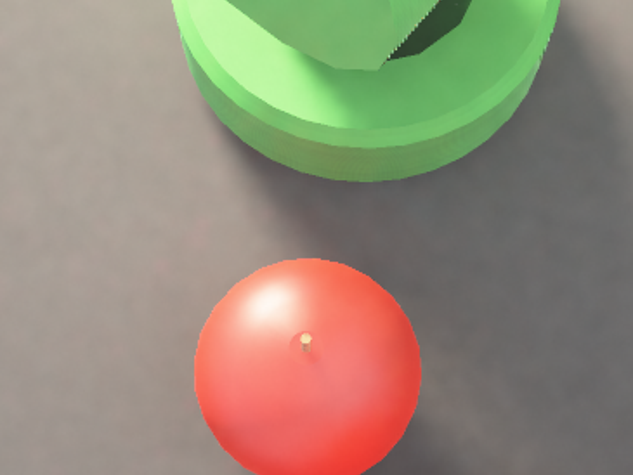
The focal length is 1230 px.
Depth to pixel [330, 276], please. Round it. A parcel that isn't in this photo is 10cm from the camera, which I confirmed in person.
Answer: Roughly 32cm.
